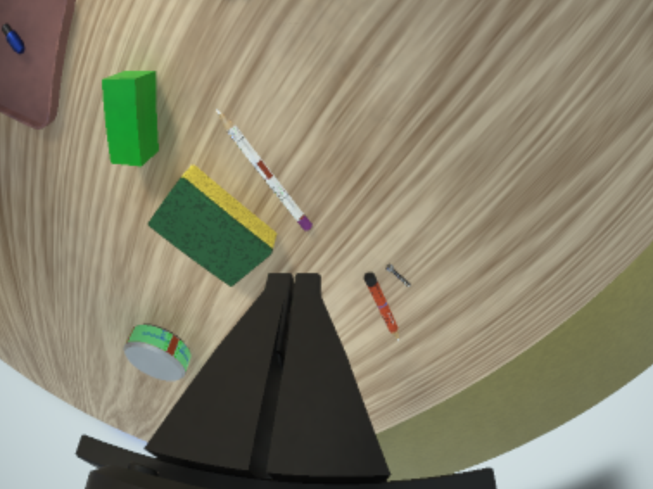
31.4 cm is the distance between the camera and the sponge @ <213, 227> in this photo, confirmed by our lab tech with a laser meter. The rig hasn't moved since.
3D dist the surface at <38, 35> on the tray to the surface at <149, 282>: 35.1 cm
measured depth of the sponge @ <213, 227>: 31.4 cm
